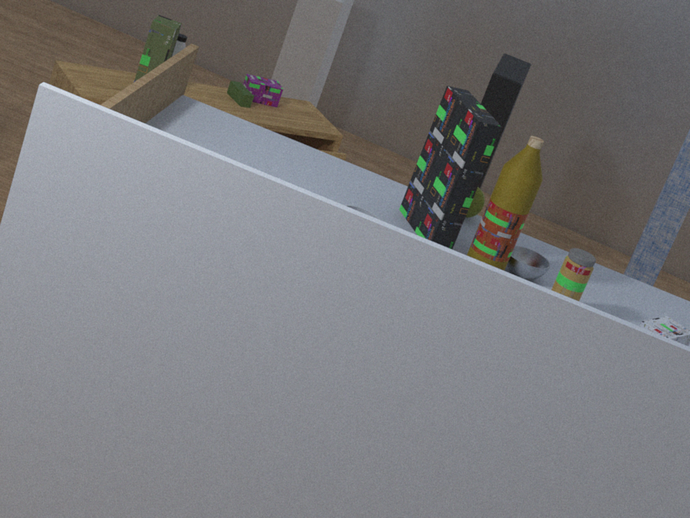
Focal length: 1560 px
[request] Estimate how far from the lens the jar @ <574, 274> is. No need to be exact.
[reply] Looks like 325 cm.
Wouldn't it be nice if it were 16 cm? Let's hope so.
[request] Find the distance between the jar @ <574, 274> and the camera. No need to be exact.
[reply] Roughly 325 cm.
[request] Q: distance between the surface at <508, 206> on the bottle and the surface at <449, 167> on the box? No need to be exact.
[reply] Roughly 16 cm in a straight line.
